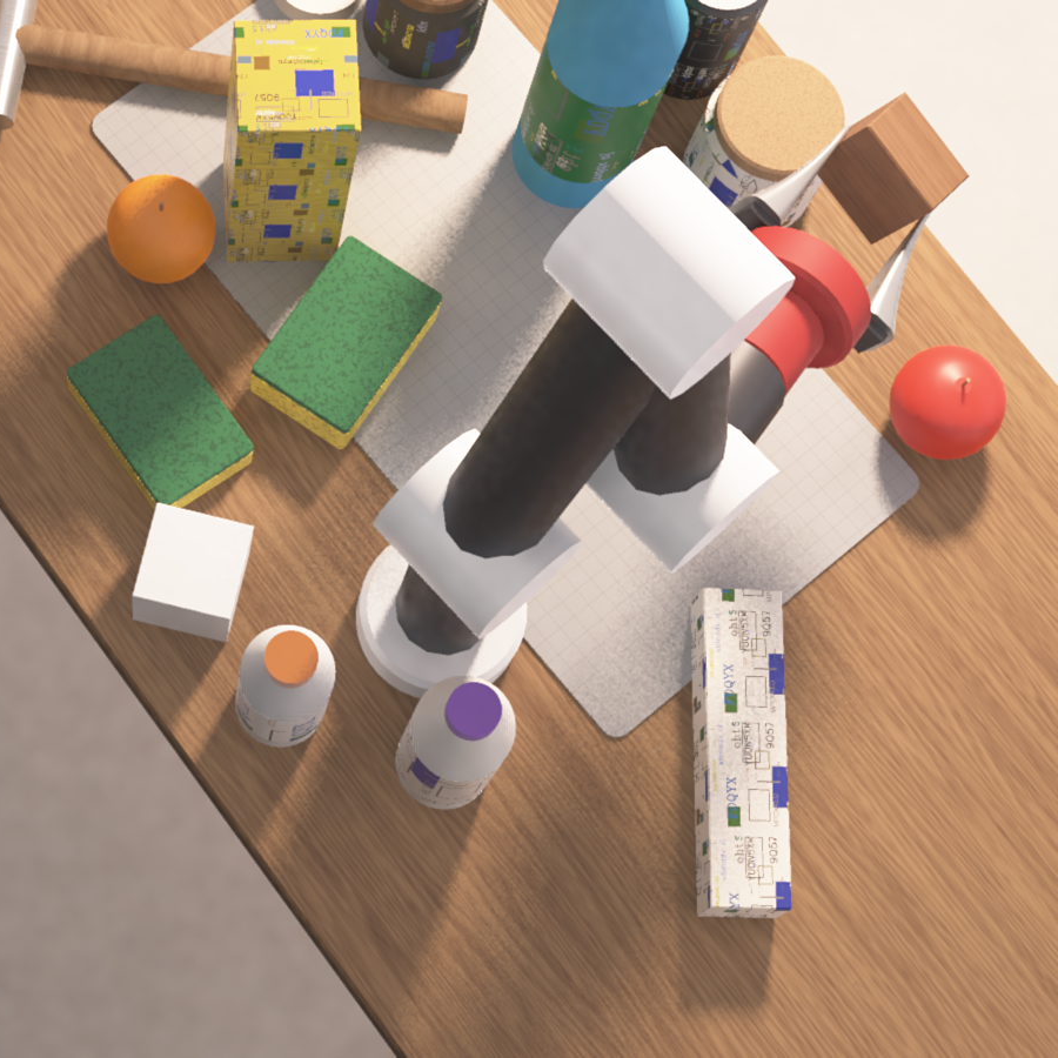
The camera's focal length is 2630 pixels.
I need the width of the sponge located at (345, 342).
0.07m
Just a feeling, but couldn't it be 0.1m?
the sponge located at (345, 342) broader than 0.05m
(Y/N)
Y
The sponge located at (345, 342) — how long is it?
0.11m
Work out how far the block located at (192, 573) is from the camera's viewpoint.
1.52m
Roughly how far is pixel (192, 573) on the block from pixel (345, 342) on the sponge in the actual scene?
0.18m
